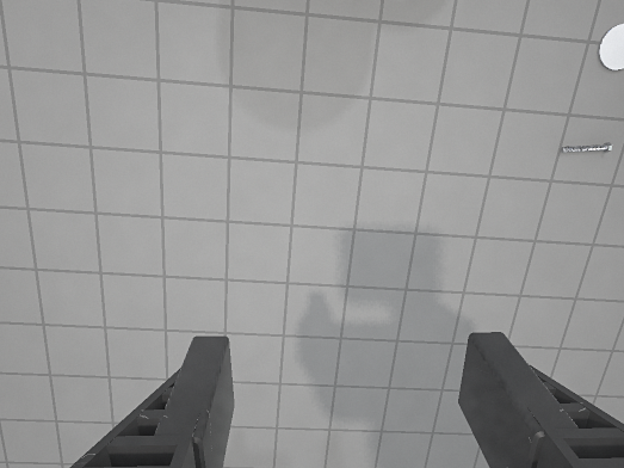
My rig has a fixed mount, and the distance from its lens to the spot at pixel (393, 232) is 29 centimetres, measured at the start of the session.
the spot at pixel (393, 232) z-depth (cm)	29
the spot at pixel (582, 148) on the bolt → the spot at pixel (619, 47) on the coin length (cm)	6.3
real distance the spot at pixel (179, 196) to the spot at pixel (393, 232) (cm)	14.9
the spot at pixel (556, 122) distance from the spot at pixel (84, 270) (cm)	33.6
